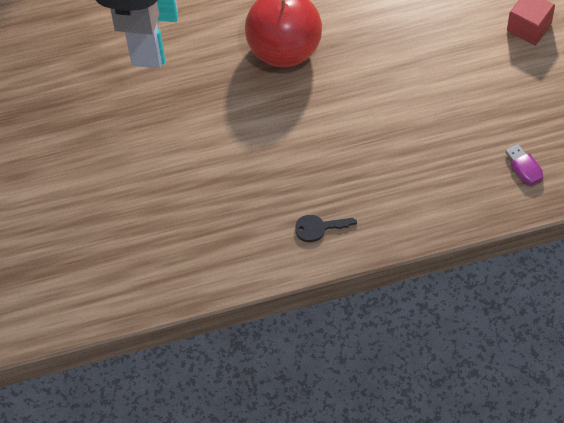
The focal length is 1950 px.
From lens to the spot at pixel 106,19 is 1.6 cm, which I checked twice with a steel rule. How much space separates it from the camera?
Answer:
I think there's been a mix-up: it looks like 1.62 m, not 1.6 cm.
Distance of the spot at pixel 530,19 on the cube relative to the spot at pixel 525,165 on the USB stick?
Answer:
0.13 m
